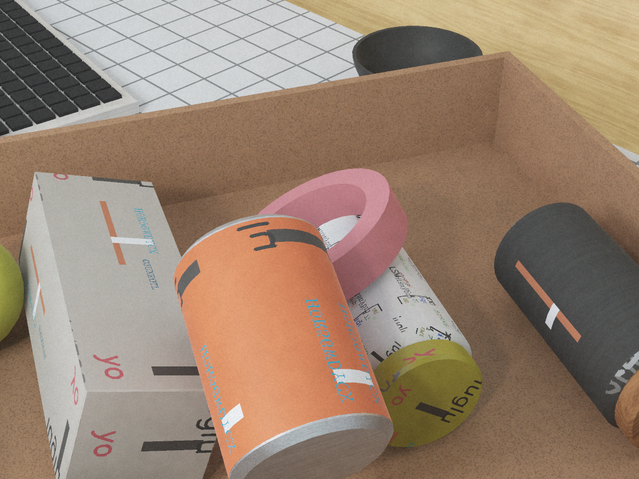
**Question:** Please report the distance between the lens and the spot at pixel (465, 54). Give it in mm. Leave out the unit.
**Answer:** 852

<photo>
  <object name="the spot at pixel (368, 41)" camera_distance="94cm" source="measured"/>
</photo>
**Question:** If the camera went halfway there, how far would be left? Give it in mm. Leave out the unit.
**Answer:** 470

